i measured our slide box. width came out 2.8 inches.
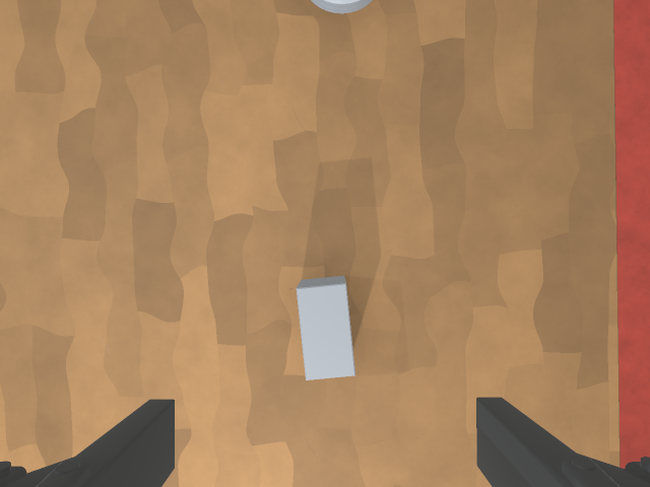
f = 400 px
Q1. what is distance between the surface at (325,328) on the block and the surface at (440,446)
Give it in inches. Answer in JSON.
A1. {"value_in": 7.8}

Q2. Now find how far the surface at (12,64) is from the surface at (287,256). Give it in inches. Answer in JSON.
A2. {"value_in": 13.9}

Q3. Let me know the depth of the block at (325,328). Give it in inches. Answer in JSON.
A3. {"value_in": 13.9}

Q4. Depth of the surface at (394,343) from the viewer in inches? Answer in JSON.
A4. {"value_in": 16.4}

